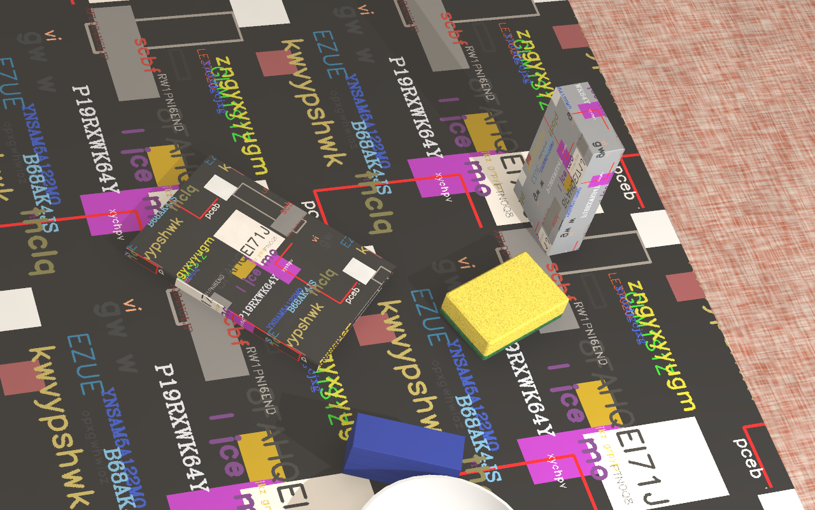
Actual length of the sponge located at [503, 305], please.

The overall length of the sponge located at [503, 305] works out to 0.11 m.

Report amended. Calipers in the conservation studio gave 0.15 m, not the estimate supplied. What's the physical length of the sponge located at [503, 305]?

The overall length of the sponge located at [503, 305] works out to 0.15 m.

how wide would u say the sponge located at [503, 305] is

In reality, the sponge located at [503, 305] is 0.1 m wide.

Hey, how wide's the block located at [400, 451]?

The physical width of the block located at [400, 451] comes out to 0.07 m.

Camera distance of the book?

The camera sees the book at a depth of 2.93 m.

